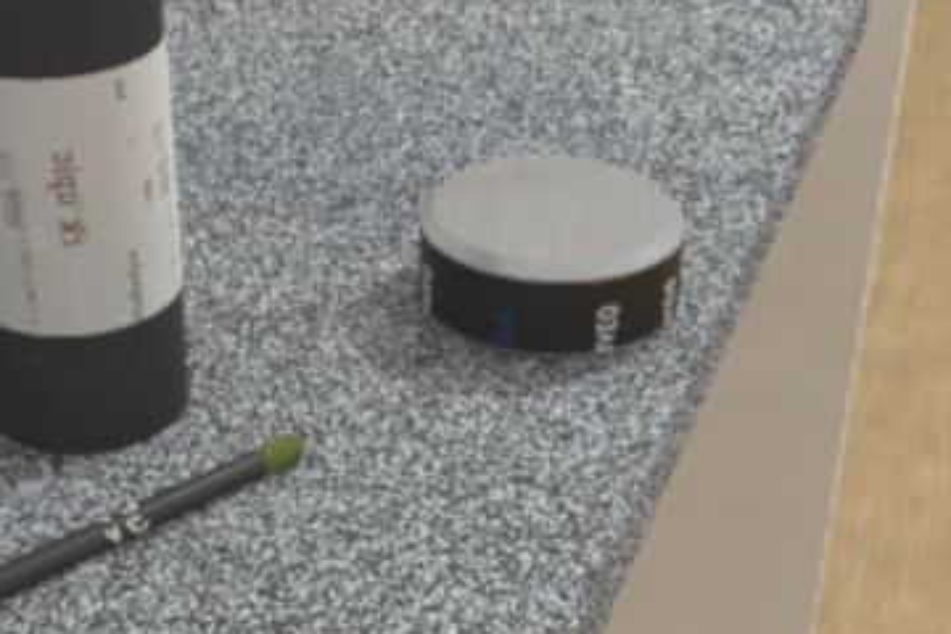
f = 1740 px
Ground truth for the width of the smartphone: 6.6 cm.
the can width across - 8 cm.
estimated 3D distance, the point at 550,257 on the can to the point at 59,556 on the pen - 17.5 cm.
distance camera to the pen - 44.5 cm.
